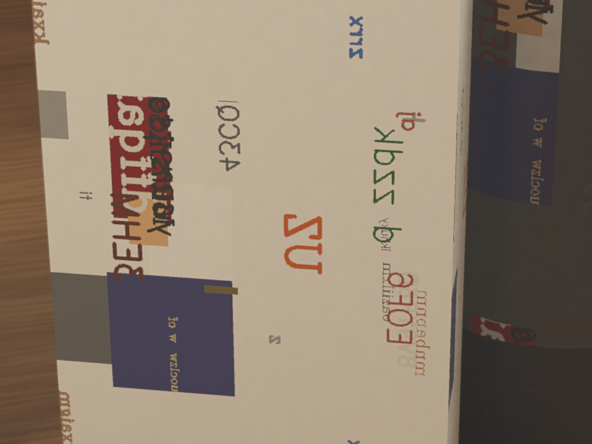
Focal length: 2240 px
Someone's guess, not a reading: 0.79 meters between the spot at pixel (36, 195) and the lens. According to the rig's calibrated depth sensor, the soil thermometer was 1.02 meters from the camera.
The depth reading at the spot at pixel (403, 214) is 0.5 meters.
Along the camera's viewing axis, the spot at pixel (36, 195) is 0.72 meters out.
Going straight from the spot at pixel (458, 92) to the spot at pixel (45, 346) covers 0.2 meters.
